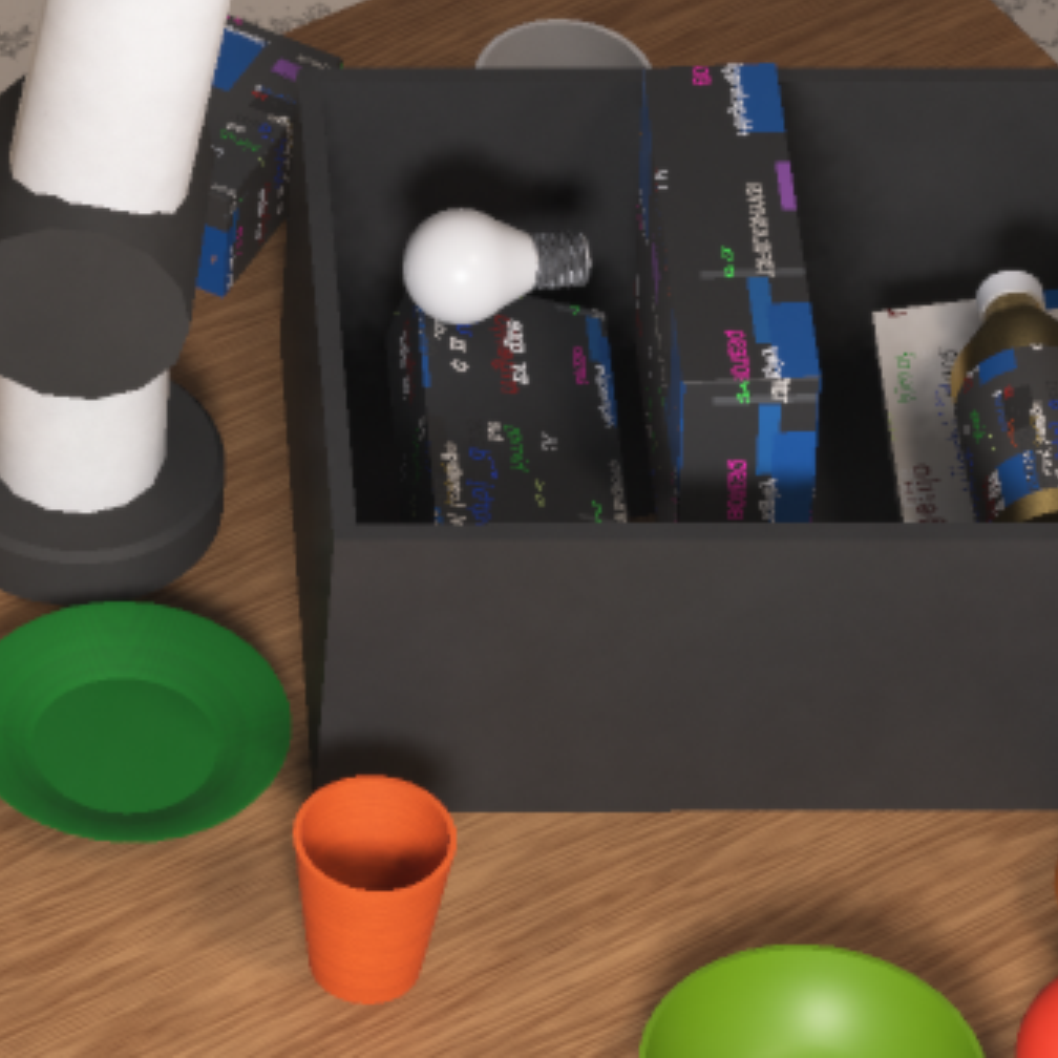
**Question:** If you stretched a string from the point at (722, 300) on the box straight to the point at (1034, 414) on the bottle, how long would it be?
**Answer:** 0.15 m

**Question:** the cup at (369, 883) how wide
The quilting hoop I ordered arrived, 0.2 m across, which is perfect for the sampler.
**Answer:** 0.06 m

